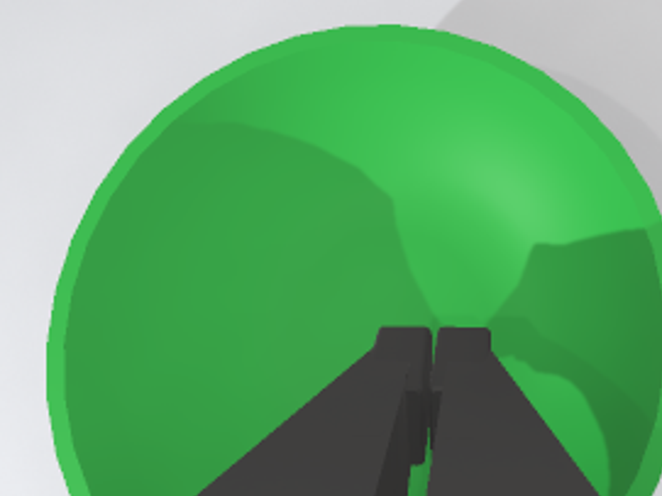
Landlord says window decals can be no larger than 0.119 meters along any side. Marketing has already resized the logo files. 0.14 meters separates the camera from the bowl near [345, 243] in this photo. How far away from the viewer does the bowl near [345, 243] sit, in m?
0.14 meters.
